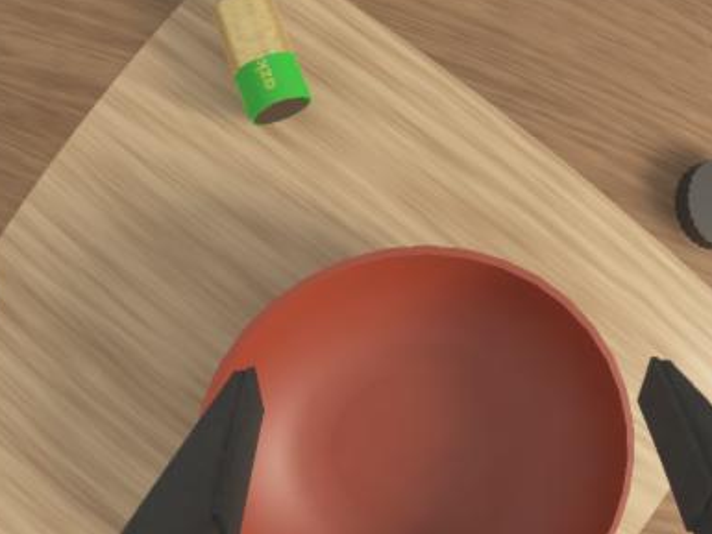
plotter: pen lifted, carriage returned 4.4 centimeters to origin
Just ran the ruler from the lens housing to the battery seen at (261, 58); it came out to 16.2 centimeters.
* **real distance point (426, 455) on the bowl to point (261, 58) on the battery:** 12.4 centimeters
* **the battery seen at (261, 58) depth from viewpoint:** 16.2 centimeters
